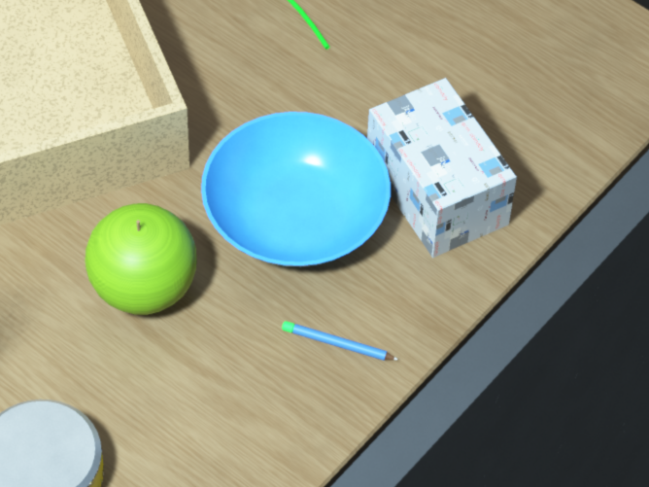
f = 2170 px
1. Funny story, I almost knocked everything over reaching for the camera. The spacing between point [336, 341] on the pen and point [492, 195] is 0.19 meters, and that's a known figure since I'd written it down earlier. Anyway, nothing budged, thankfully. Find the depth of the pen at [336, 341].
1.91 meters
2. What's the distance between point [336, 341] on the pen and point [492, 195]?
0.19 meters
